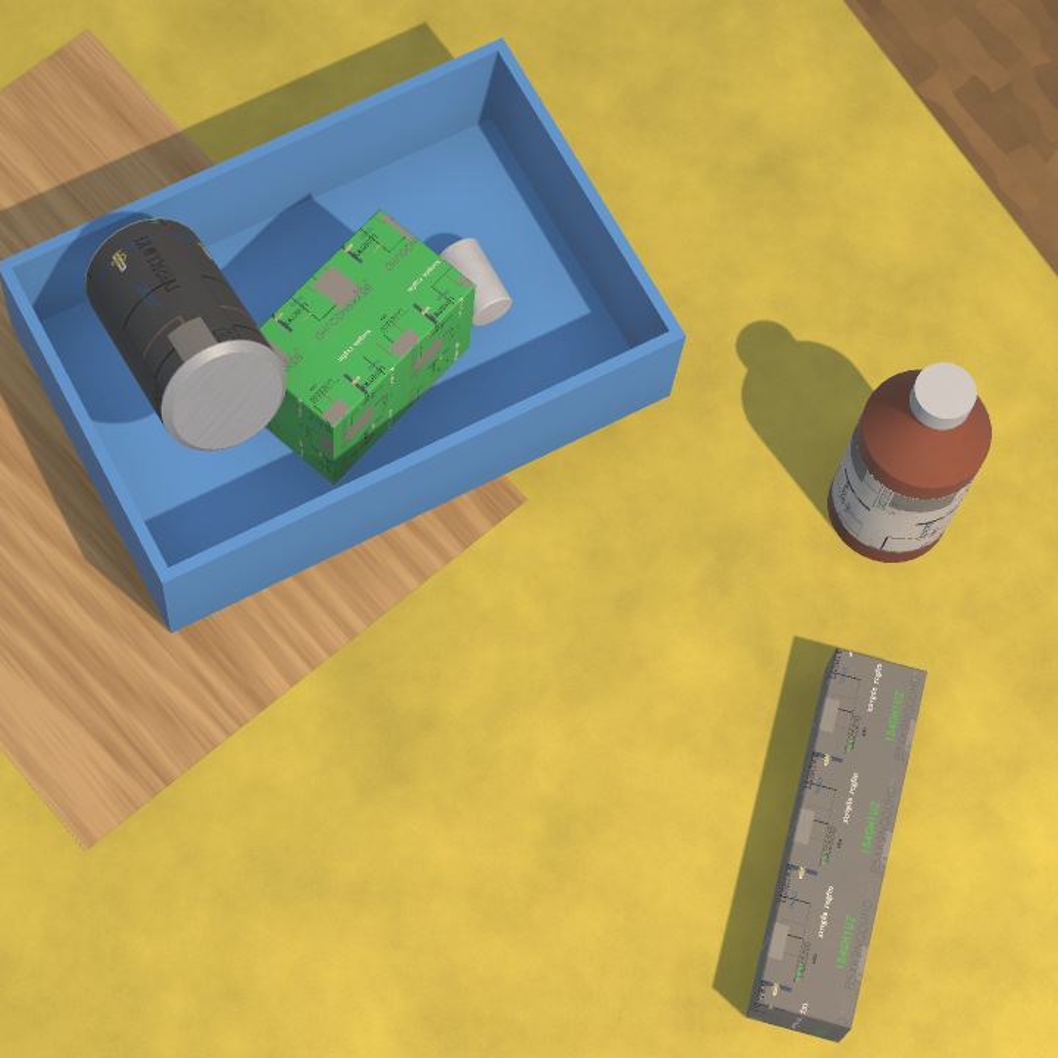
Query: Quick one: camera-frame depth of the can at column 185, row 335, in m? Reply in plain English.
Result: Seen from the camera, the can at column 185, row 335 lies at a depth of 1.34 m.
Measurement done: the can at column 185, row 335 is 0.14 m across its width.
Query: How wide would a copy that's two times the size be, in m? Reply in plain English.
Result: That comes to 0.28 m.
